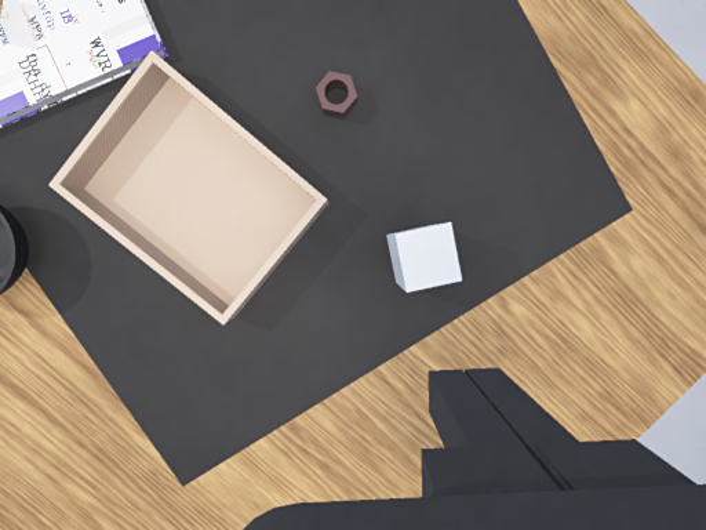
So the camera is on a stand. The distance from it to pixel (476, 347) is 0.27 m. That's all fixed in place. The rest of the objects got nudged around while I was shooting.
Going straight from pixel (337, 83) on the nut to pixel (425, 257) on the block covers 0.14 m.
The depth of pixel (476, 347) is 0.27 m.
